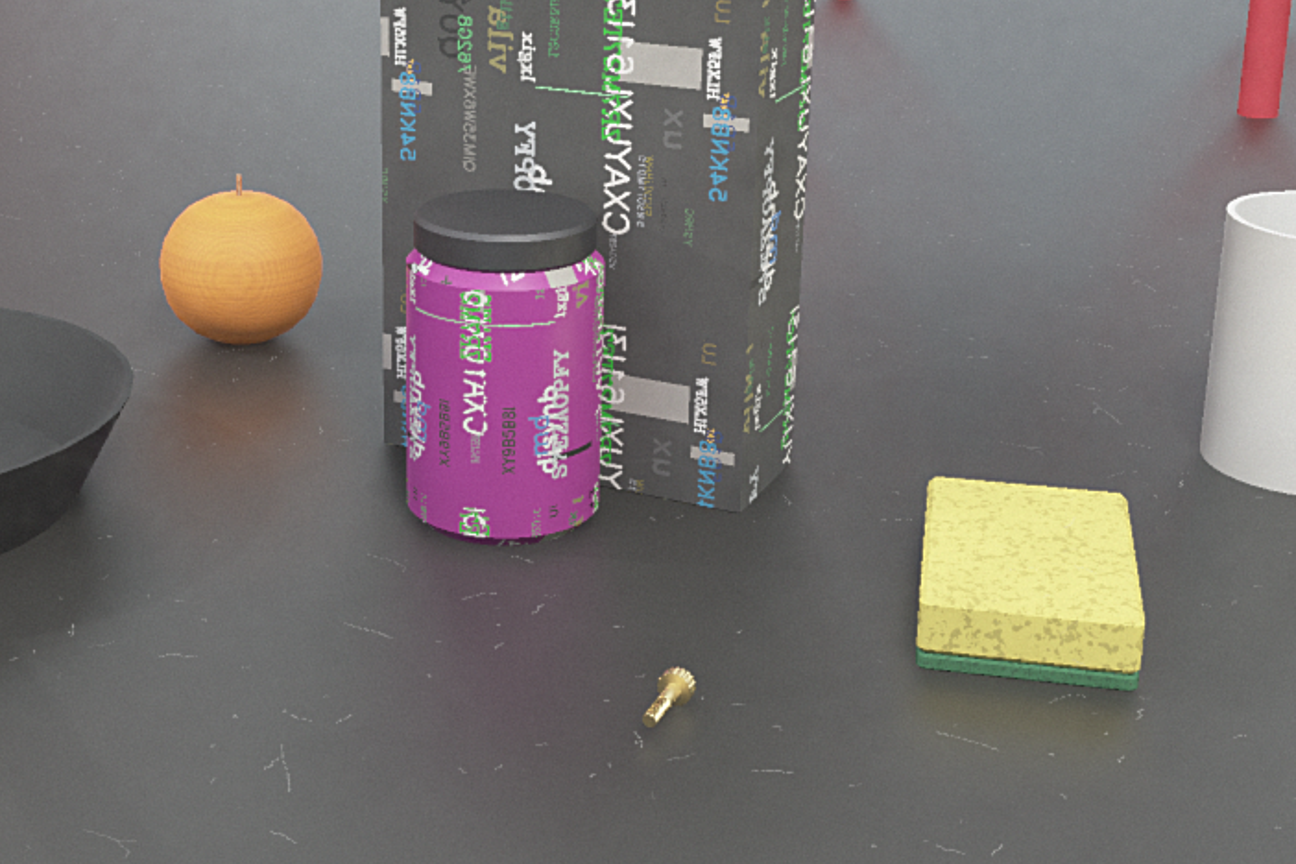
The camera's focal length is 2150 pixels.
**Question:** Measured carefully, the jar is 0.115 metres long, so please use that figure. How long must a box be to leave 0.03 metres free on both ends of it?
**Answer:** 0.175 metres

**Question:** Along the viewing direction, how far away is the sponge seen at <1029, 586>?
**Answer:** roughly 0.612 metres

